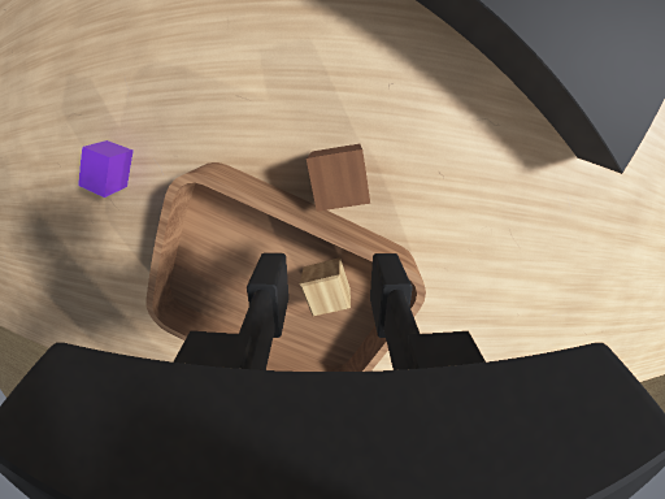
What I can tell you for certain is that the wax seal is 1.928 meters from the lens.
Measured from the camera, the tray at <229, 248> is 0.189 meters away.
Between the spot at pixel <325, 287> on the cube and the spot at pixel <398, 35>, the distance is 0.142 meters.
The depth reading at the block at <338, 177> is 0.145 meters.
